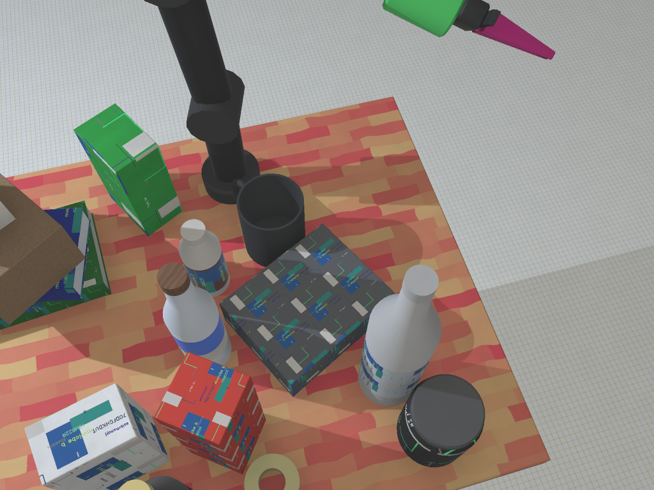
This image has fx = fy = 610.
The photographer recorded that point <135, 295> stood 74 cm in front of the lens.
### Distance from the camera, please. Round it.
74 cm

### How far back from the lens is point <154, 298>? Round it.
74 cm

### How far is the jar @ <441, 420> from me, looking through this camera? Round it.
57 cm

